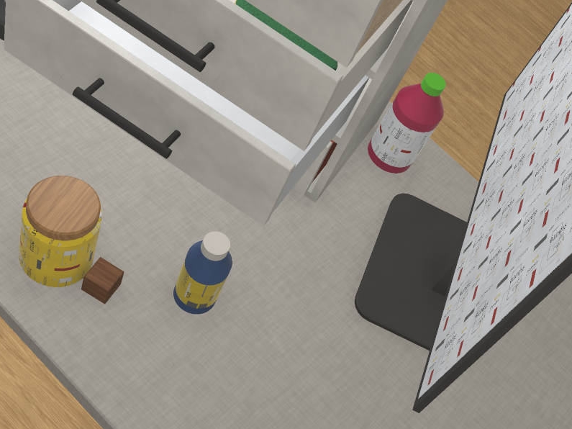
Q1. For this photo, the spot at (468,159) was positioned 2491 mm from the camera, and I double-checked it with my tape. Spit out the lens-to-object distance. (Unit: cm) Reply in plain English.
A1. That's given as 249.1 centimetres.

